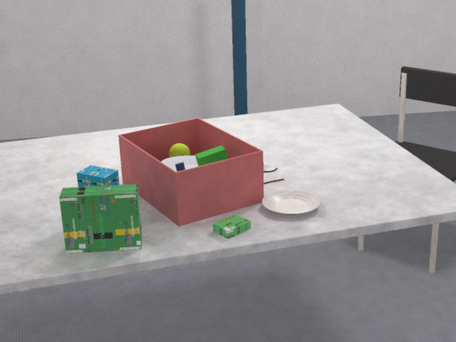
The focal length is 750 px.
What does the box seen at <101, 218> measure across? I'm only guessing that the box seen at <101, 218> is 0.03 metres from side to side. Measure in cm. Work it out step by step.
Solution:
Distance ≈ 202.6 cm
Edge pixels: (62, 220), (140, 216)
Size in pixels = √((140 - 62)² + (220 - 216)²) = 78 px
True size = distance × size in pixels / focal length = 202.6 × 78 / 750 = 21.1 cm
